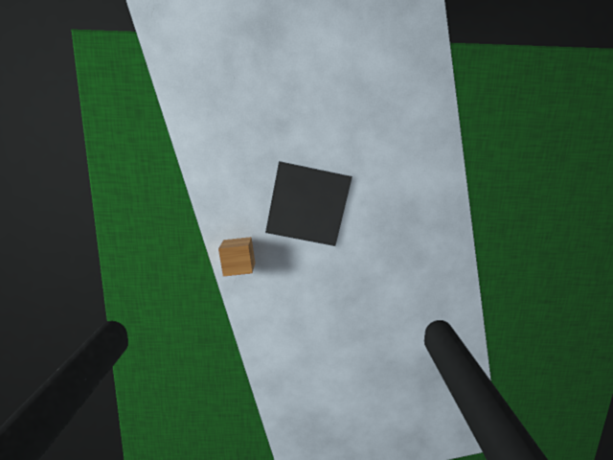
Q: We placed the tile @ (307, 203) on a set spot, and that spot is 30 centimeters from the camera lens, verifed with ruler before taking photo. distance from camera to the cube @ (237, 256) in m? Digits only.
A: 0.288
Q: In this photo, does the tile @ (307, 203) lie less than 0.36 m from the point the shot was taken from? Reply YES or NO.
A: YES
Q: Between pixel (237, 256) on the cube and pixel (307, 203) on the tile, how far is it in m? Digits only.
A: 0.067
